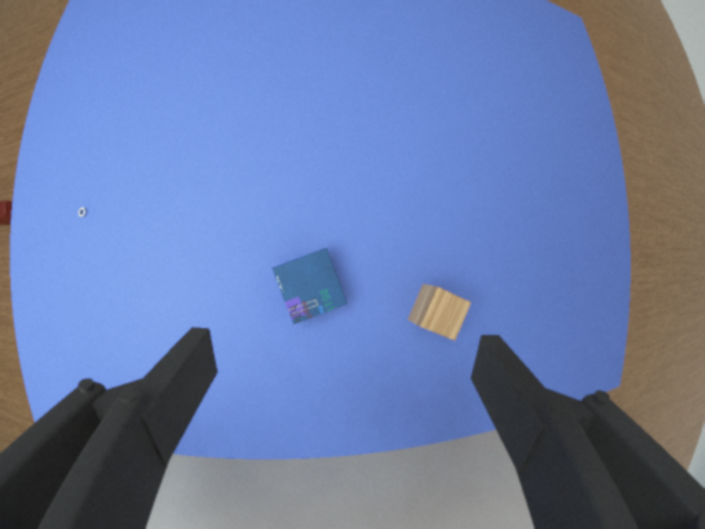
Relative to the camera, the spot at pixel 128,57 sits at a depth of 36 cm.
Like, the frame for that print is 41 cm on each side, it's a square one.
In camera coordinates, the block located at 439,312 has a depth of 38 cm.
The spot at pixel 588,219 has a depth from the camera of 48 cm.
